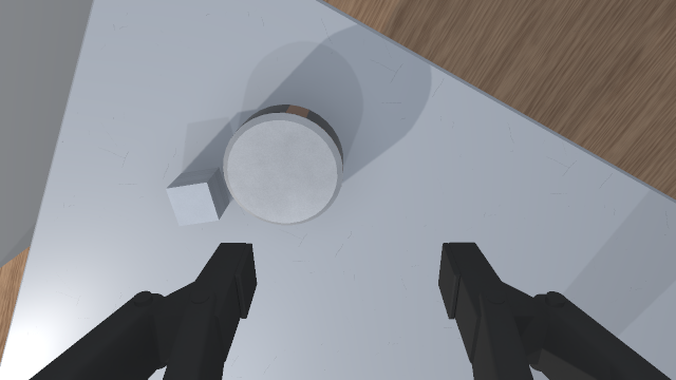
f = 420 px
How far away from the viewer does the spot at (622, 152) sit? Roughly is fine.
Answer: 38 in
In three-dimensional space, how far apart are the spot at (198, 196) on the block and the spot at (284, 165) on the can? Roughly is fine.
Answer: 3 in
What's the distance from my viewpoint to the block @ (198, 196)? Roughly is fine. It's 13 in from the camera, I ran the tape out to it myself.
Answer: 13 in
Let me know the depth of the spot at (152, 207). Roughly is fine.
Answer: 15 in
